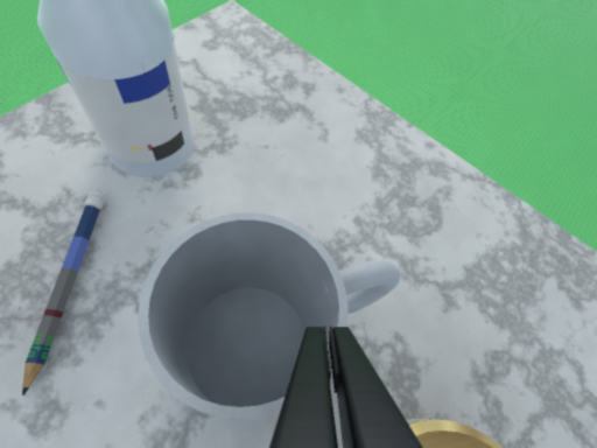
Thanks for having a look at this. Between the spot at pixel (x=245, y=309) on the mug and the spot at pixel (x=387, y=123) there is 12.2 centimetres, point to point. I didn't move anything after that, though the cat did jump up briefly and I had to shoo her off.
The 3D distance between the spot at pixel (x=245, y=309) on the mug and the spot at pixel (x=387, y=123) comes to 12.2 centimetres.
